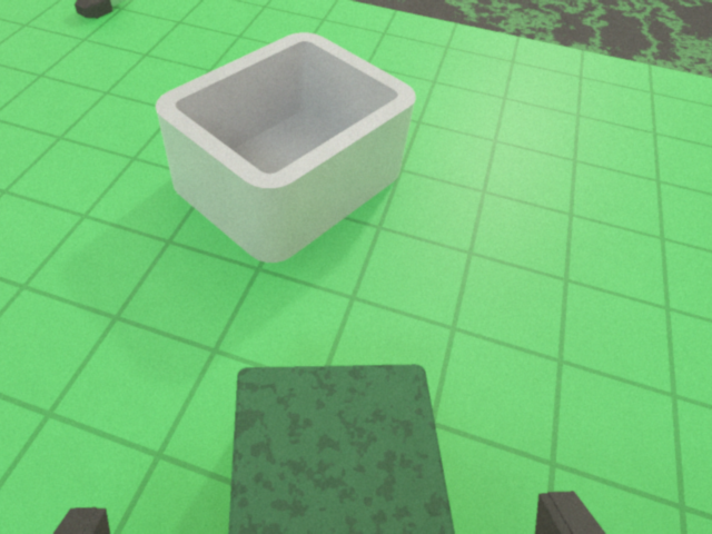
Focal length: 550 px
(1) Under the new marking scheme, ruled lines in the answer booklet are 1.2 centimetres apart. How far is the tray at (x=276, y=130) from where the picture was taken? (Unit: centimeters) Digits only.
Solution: 27.6
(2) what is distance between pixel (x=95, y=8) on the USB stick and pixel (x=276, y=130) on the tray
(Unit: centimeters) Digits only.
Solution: 15.7
